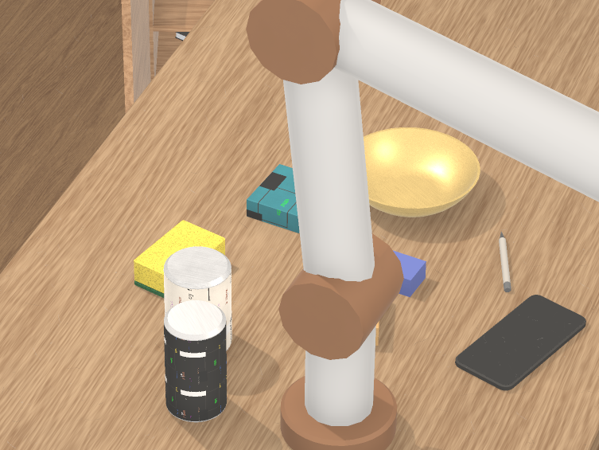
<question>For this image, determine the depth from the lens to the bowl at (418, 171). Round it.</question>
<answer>About 315 cm.</answer>
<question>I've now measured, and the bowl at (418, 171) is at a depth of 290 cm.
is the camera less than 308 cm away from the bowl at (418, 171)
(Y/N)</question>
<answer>Y.</answer>
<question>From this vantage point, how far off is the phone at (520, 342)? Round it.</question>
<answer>About 266 cm.</answer>
